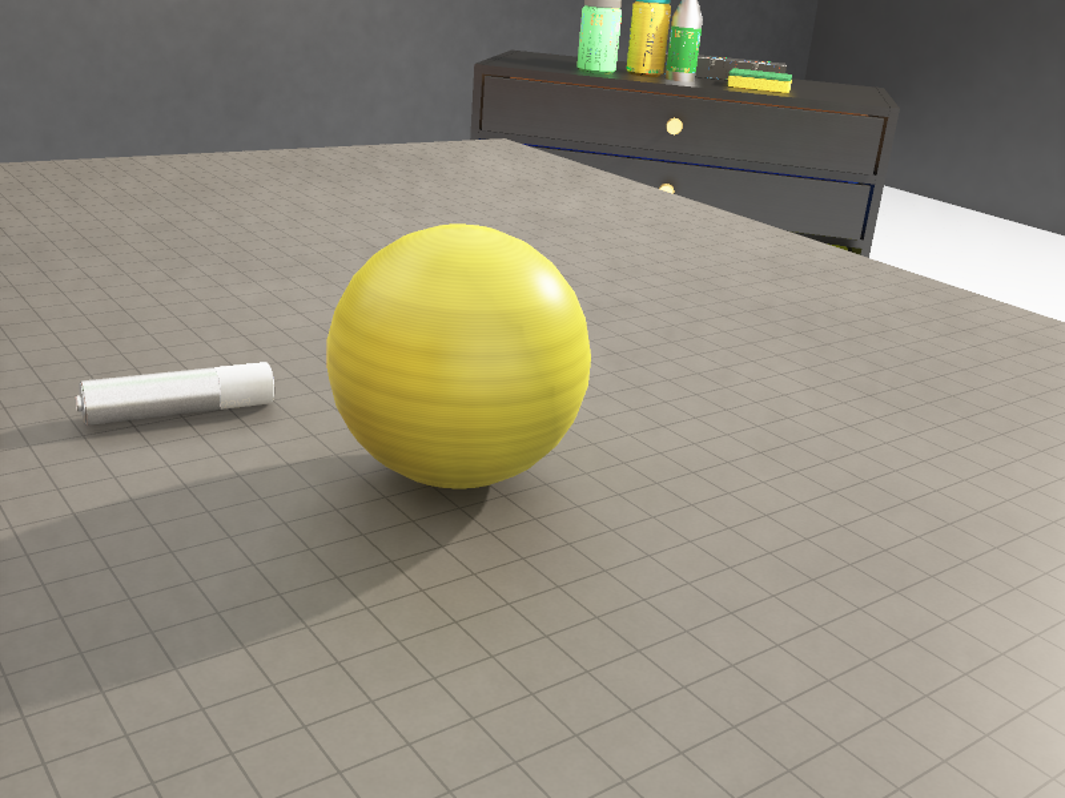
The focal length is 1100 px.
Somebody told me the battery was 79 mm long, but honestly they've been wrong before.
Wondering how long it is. 45 mm
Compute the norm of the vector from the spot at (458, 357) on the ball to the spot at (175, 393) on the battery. 87 mm
